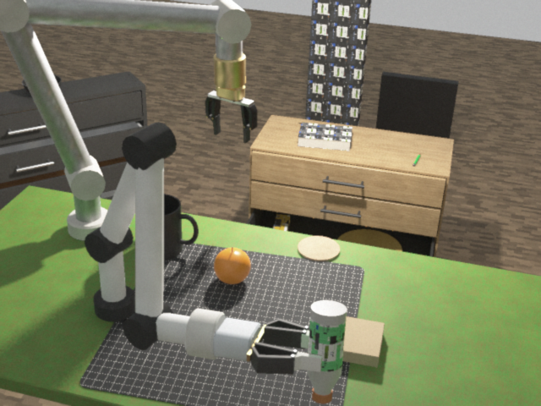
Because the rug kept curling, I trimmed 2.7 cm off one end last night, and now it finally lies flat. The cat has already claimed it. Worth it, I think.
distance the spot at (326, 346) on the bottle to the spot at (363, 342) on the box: 21 cm
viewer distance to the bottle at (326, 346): 107.1 cm
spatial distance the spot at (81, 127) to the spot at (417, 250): 125.1 cm
